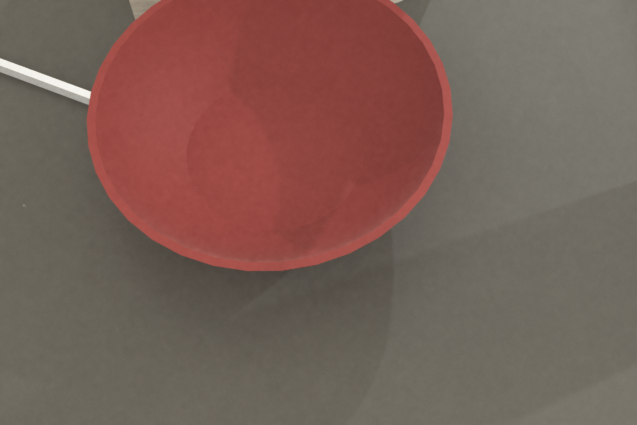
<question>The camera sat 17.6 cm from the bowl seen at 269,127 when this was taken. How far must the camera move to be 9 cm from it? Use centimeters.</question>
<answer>8.6 cm</answer>
